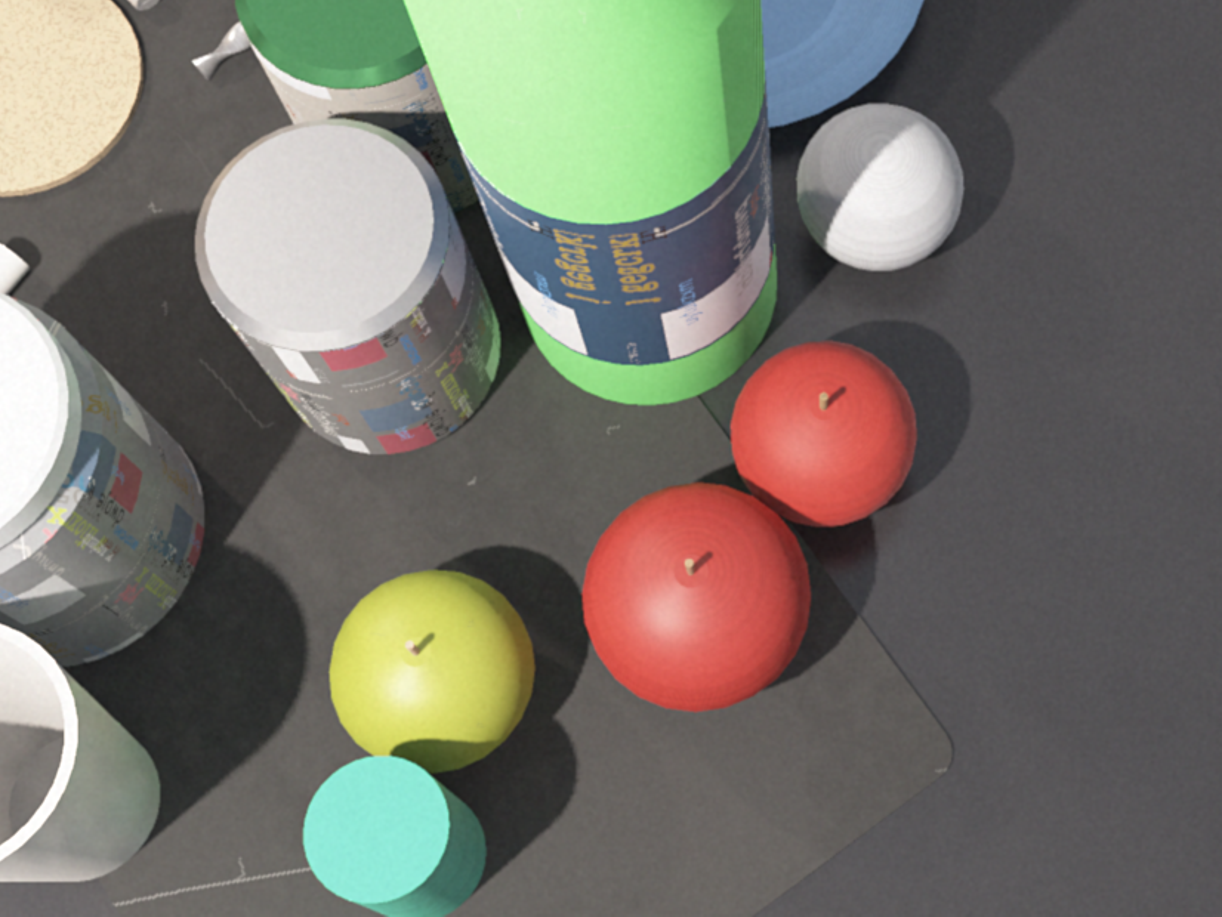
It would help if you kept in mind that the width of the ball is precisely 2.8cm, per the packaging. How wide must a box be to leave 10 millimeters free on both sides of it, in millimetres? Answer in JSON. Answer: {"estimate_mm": 48}
